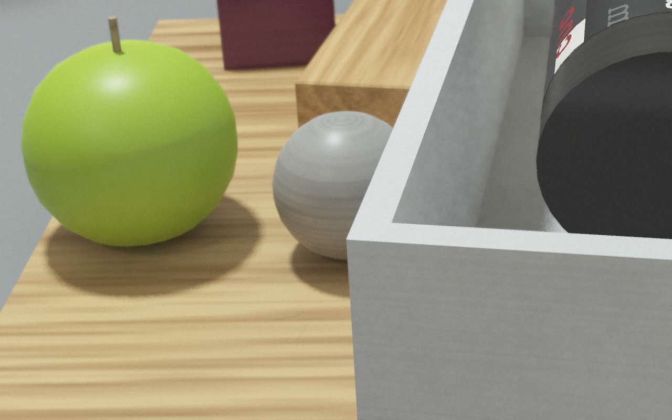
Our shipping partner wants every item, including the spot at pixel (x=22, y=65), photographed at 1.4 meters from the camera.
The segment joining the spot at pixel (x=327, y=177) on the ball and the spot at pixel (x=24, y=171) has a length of 0.141 meters.
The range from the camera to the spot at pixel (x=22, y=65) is 0.517 meters.
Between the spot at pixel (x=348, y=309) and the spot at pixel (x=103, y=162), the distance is 0.079 meters.
